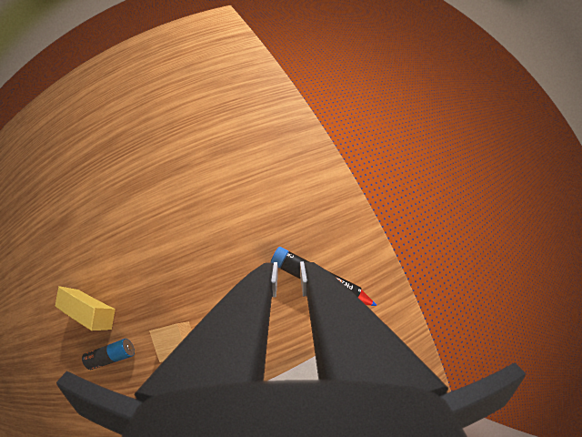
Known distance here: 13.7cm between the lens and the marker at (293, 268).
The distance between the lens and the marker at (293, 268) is 13.7cm.
